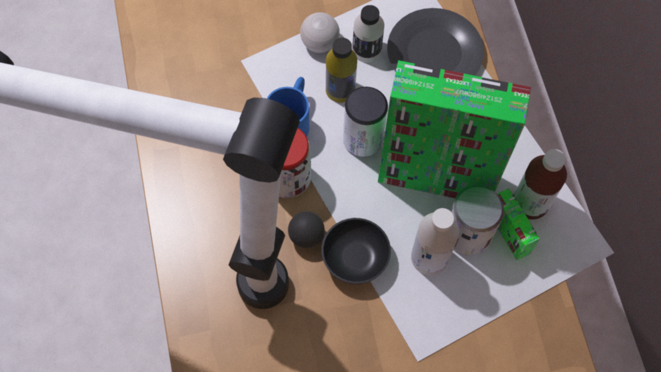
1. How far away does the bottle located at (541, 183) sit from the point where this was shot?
About 4.5 ft.
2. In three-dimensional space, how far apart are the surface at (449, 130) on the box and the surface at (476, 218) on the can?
About 0.5 ft.
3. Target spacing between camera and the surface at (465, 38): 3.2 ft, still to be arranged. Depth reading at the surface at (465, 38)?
About 5.2 ft.
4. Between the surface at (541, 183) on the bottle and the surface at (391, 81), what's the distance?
About 1.1 ft.
